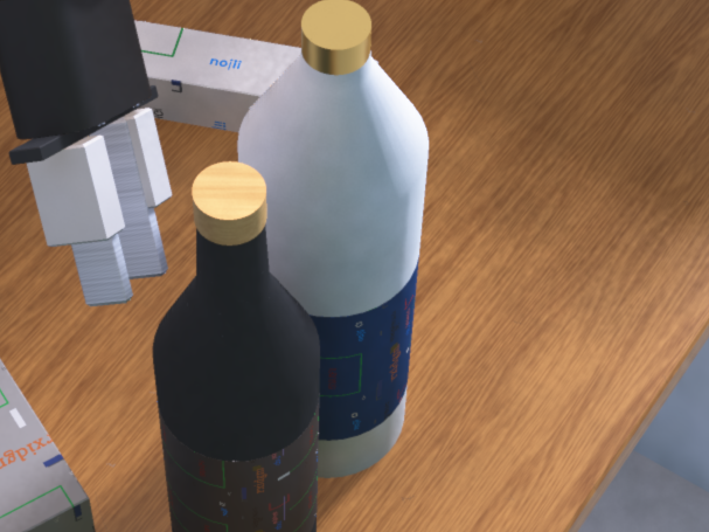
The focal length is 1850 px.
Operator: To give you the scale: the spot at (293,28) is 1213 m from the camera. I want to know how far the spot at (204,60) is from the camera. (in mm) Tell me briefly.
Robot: I'd estimate 1142 millimetres.
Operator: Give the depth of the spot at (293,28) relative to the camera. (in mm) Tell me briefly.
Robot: That 1213 m doesn't fit this picture. I'd estimate 1213 millimetres.
